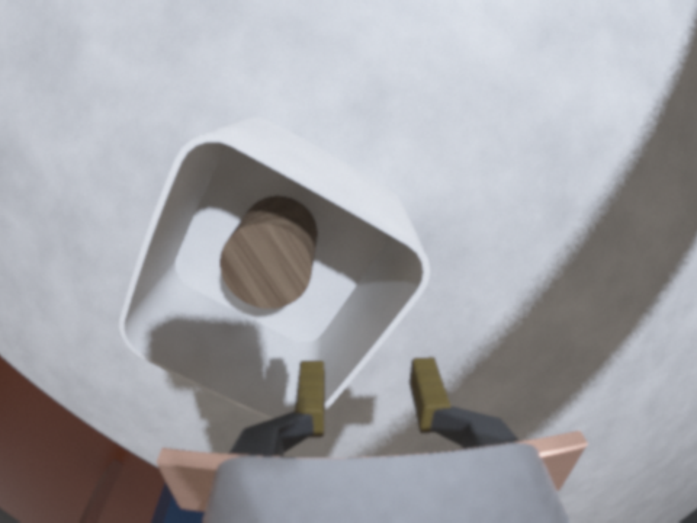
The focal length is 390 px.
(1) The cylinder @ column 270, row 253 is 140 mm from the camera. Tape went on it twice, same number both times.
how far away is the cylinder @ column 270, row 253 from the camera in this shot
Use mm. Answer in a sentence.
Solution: The answer is 140 mm.
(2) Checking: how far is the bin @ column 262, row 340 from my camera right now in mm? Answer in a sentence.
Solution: The camera is 186 mm from the bin @ column 262, row 340.
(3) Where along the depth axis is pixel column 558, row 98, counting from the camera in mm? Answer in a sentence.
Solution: That's 151 mm.
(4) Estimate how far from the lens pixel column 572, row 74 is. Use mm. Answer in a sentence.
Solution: The camera is 146 mm from pixel column 572, row 74.
